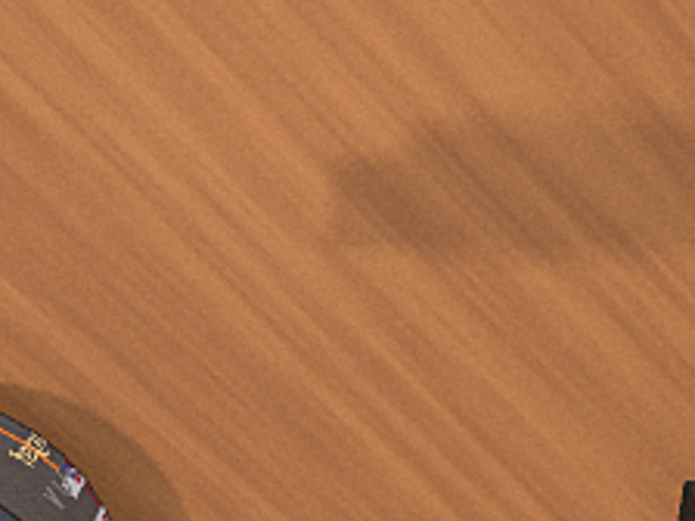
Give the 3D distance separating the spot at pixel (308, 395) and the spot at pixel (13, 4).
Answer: Going straight from the spot at pixel (308, 395) to the spot at pixel (13, 4) covers 93 mm.
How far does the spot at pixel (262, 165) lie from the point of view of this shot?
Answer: The distance between the lens and the spot at pixel (262, 165) is 185 mm.
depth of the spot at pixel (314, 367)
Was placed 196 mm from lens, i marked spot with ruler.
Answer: Measured from the camera, the spot at pixel (314, 367) is 196 mm away.
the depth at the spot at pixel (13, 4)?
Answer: Relative to the camera, the spot at pixel (13, 4) sits at a depth of 177 mm.
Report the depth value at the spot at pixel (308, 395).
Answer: In camera coordinates, the spot at pixel (308, 395) has a depth of 198 mm.
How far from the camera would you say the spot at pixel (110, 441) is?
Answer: The spot at pixel (110, 441) is at a depth of 202 mm.
